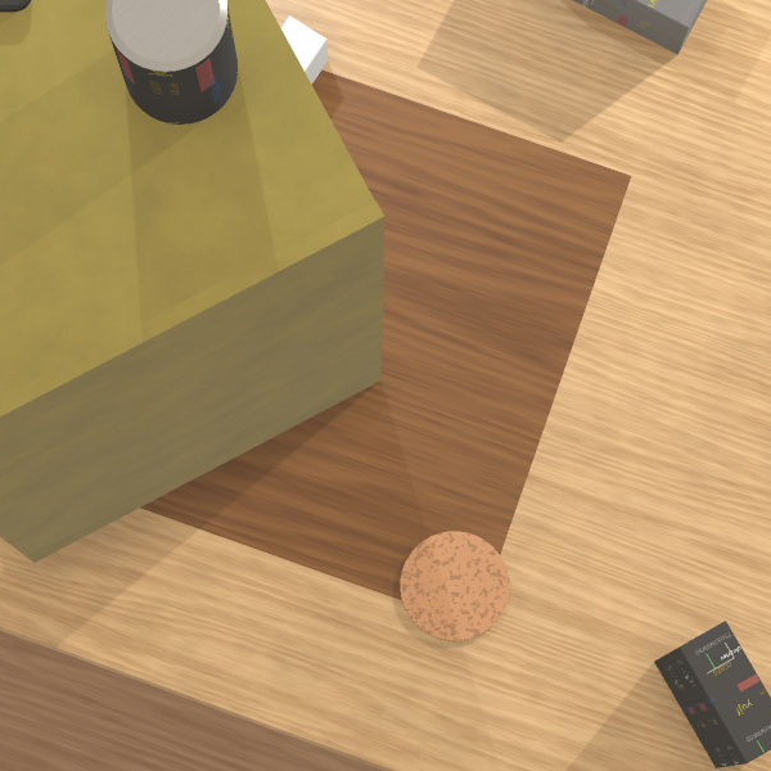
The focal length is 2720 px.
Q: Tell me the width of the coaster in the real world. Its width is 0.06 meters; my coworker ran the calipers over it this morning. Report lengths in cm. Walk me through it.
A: True span = 6.0 cm, as given
There's nothing to calculate: the width is 6.0 cm.
